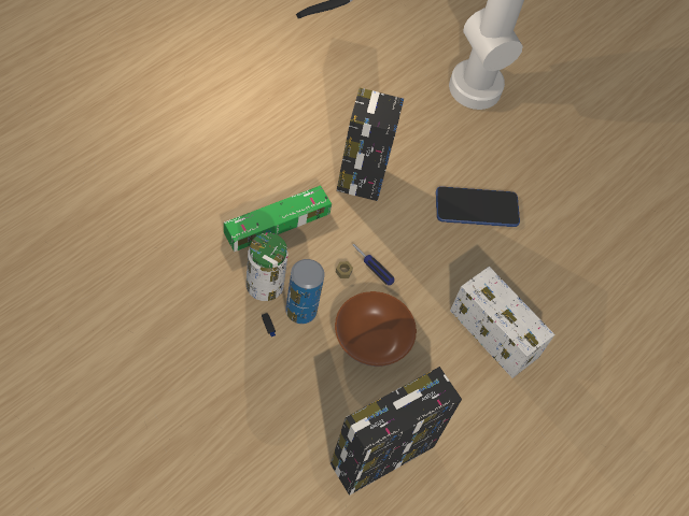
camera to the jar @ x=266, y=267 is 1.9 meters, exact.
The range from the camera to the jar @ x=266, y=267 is 1.9 meters.
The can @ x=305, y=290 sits 1.9 meters from the camera.
